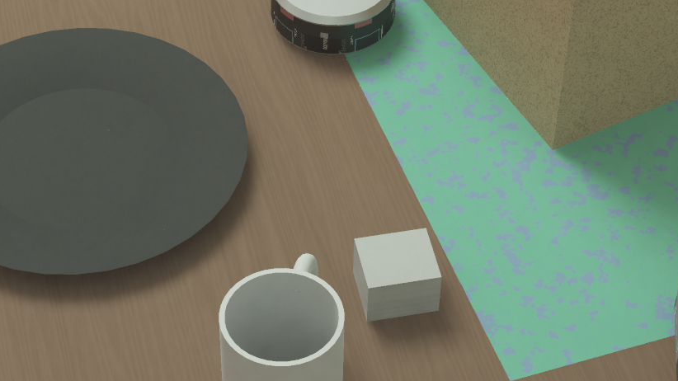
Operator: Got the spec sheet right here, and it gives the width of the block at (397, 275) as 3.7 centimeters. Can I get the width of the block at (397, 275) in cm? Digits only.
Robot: 3.7
